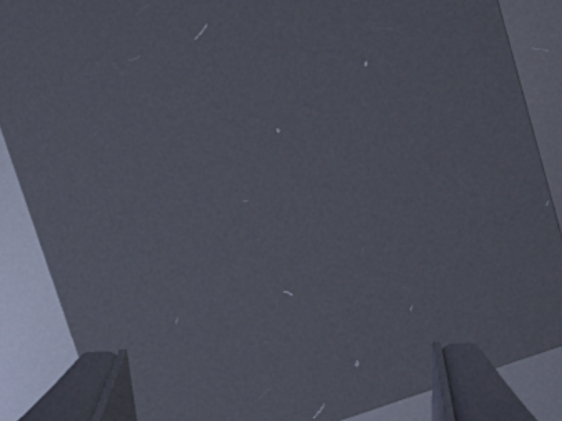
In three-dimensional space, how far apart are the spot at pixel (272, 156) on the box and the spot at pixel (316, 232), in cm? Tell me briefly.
Around 3.2 cm.
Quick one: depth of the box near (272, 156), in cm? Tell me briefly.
33.8 cm, roughly.
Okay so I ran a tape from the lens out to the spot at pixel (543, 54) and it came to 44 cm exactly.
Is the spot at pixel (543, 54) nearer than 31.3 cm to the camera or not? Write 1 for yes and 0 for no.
0
